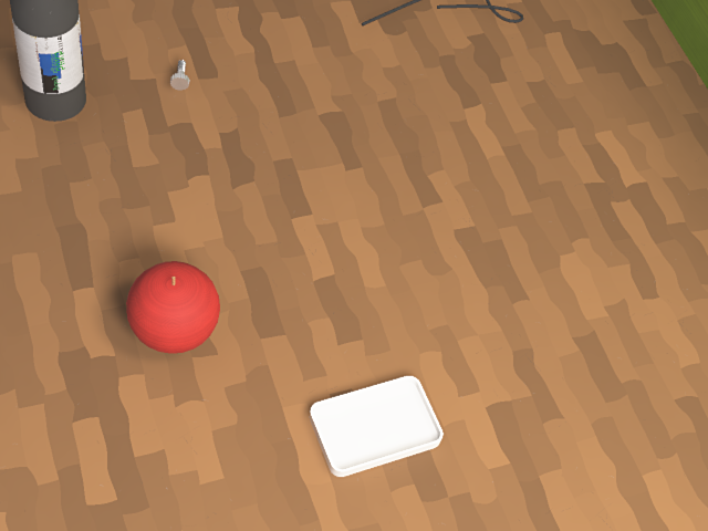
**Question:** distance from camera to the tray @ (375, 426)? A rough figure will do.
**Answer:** 100 cm.

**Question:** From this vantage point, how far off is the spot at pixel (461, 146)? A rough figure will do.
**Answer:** 120 cm.

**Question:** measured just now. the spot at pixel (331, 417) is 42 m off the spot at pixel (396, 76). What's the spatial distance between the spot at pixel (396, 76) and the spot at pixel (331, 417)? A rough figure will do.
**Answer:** I think there's been a mix-up: it looks like 42 cm, not 42 m.

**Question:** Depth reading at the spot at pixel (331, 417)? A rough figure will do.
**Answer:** 100 cm.

